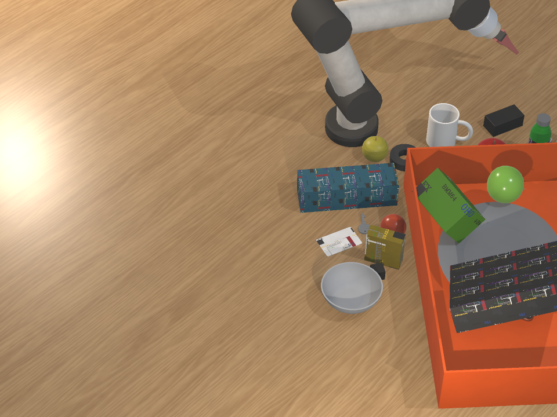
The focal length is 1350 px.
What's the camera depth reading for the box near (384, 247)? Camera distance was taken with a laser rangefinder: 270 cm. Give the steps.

Depth = 270.0 cm (your figure)
There's nothing to calculate: the depth is 270.0 cm.
